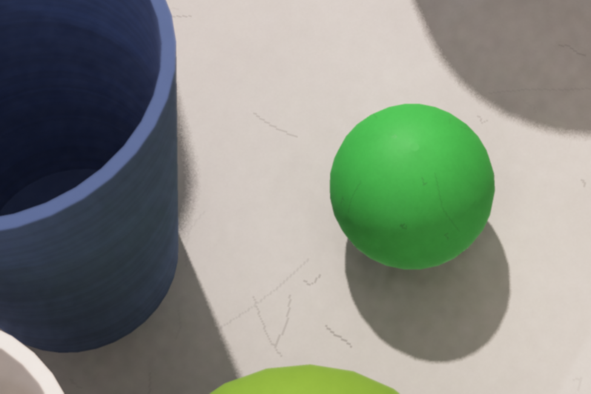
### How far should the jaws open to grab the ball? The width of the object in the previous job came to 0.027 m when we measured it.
In reality, the ball is 0.041 m wide.

